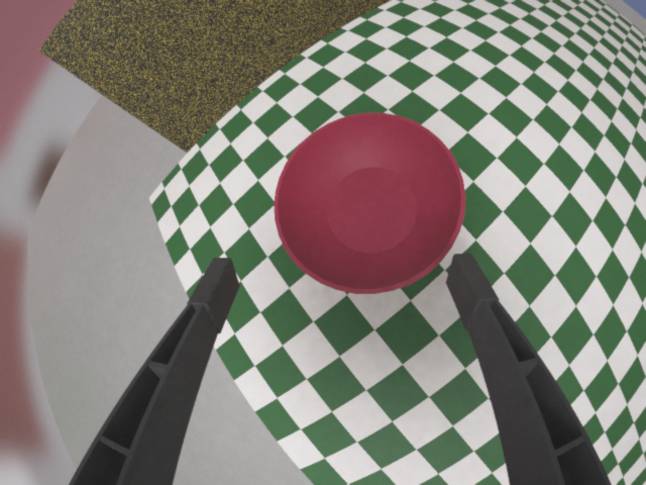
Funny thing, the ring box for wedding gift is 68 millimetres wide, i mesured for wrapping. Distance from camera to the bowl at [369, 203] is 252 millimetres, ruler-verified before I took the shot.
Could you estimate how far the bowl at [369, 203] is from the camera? 252 millimetres from the camera.
